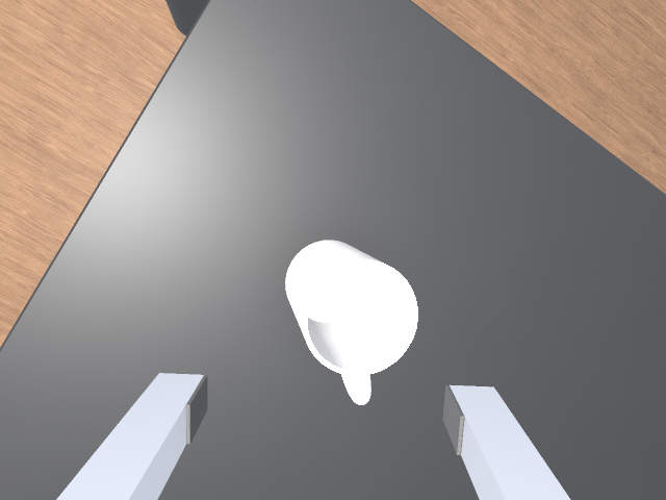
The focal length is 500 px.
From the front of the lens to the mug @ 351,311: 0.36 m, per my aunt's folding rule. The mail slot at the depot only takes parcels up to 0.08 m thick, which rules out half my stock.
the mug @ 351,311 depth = 0.36 m.
